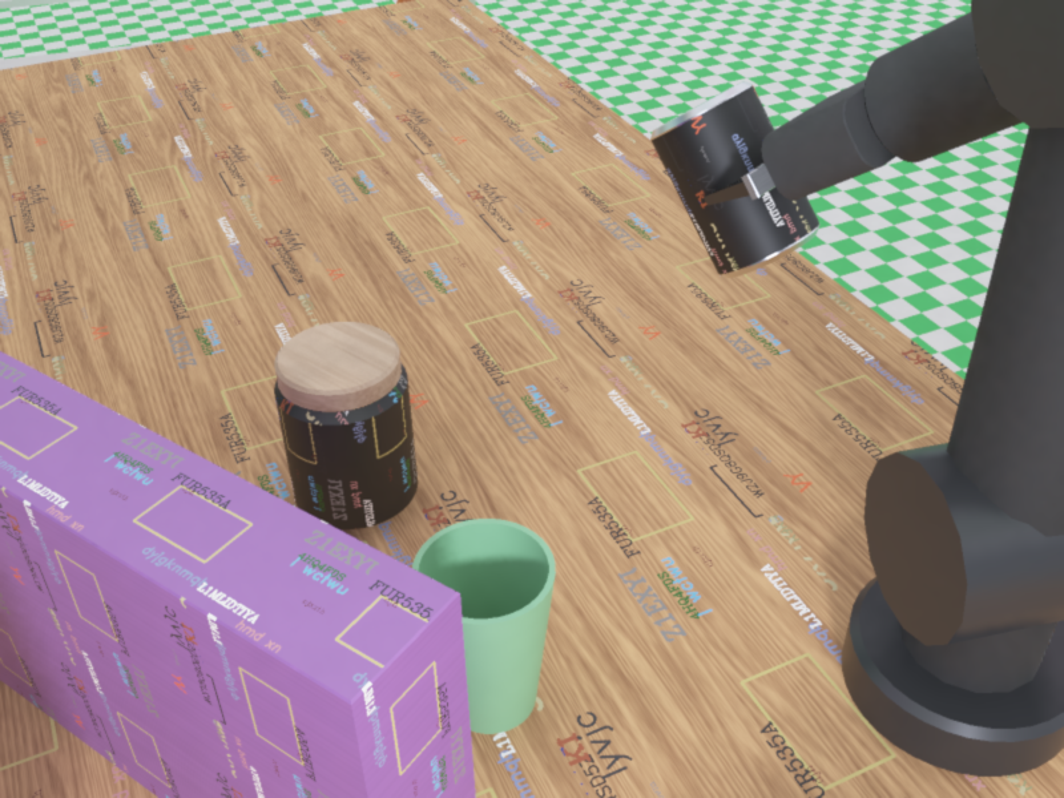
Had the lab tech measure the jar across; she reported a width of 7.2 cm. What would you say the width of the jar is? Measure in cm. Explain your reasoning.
Real size ≈ 7.2 cm (as stated)
So the width is 7.2 cm.
